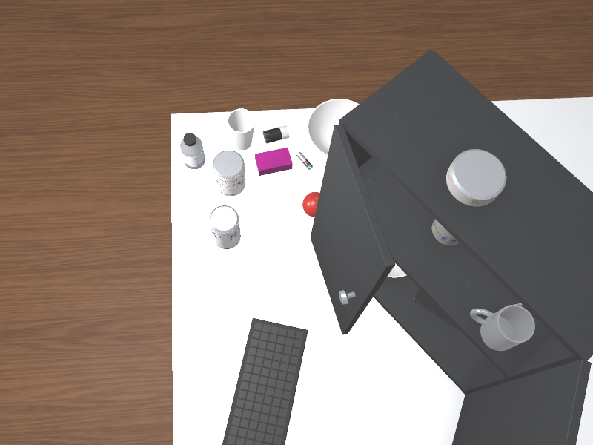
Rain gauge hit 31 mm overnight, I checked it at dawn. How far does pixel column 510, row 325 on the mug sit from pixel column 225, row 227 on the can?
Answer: approx. 621 mm
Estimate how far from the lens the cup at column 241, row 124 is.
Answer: approx. 1521 mm
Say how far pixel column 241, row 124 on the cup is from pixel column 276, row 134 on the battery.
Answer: approx. 91 mm
